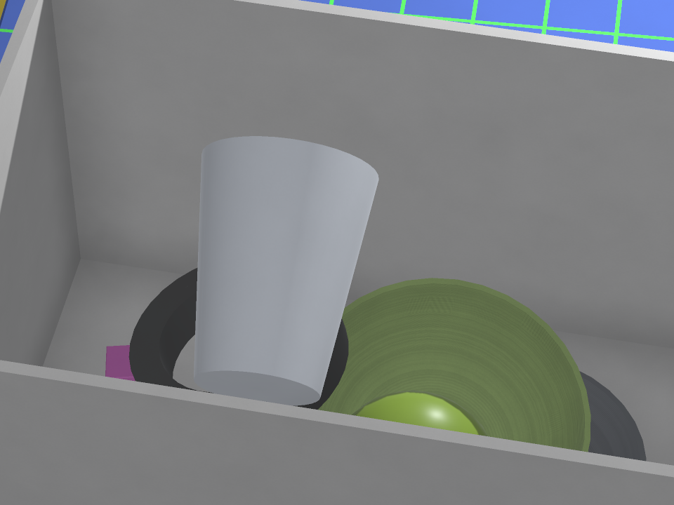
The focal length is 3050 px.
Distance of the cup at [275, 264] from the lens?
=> 1.43 meters
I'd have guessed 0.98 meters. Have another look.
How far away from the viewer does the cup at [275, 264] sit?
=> 1.43 meters
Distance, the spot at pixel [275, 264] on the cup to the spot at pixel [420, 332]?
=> 0.16 meters
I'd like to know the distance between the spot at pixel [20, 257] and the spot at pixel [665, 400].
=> 0.35 meters
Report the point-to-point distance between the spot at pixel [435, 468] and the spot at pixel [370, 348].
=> 0.22 meters
